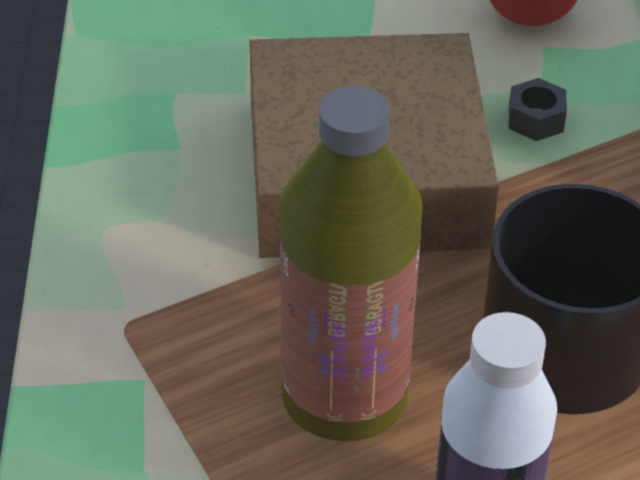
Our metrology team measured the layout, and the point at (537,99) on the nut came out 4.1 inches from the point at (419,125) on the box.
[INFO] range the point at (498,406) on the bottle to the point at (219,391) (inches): 7.1
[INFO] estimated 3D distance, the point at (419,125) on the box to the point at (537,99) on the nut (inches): 4.1
